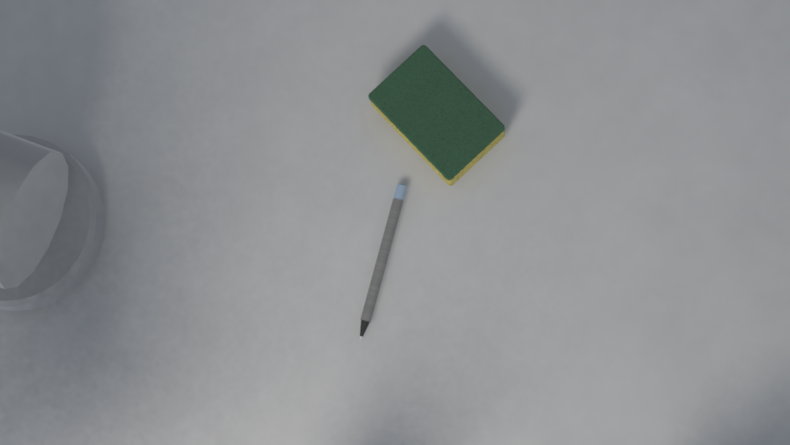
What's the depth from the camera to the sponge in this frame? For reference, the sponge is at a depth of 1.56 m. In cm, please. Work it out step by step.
Depth ≈ 156.0 cm (your figure)
No estimate is needed, so the answer is 156.0 cm.
